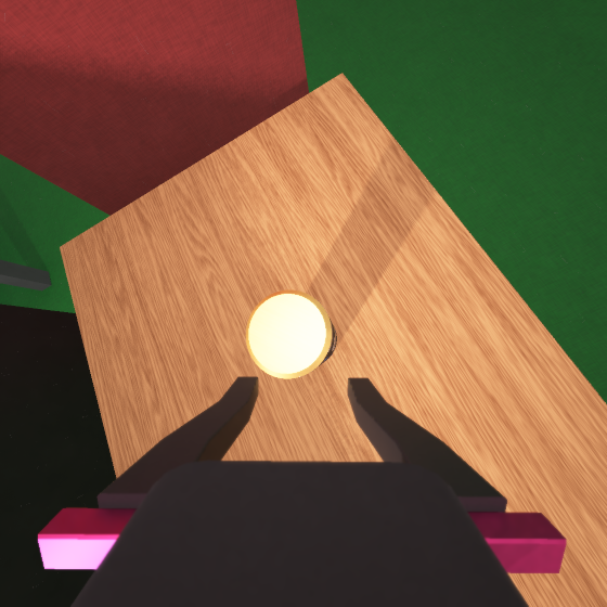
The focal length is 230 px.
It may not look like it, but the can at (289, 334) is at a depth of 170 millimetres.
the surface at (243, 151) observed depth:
361 millimetres
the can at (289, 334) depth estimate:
170 millimetres
